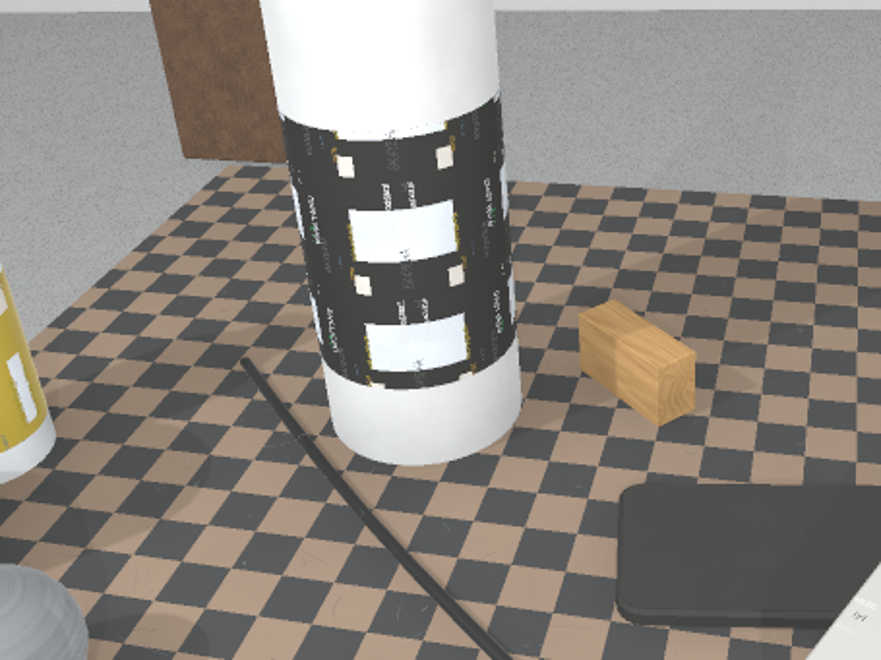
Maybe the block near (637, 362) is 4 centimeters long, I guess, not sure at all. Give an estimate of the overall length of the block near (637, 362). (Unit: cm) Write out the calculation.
Depth ≈ 53.2 cm
Endpoints: (580, 317), (694, 403)
Span in pixels = √((694 - 580)² + (403 - 317)²) = 143 px
Focal length ≈ 1160 px
Actual span = depth · span in pixels / focal length = 53.2 · 143 / 1160 = 6.6 cm
